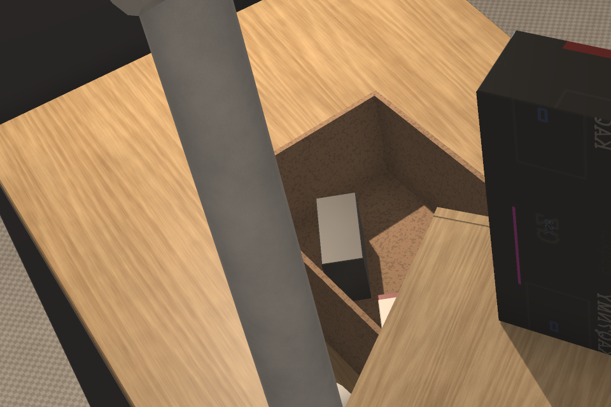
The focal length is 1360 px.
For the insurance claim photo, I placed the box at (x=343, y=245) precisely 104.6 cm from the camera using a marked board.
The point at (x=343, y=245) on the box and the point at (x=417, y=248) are 7.9 cm apart.
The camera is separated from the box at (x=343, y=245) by 104.6 cm.
